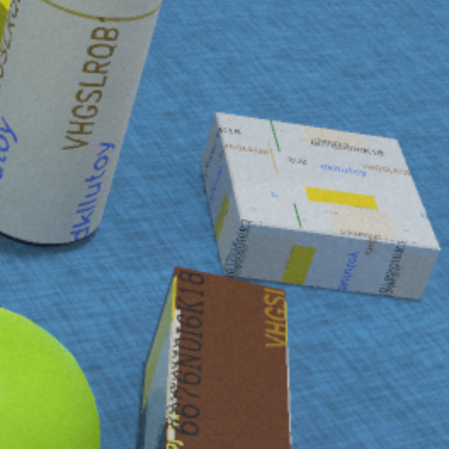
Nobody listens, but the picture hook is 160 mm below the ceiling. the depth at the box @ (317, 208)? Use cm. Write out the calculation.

True size: about 9.1 cm
Edge pixels: (205, 191), (428, 220)
Apparent size = sqrt((428 - 205)^2 + (220 - 191)^2) = 225 px
Focal length: about 1610 px
Depth = focal length * true size / apparent size = 1610 * 9.1 / 225 = 65.1 cm
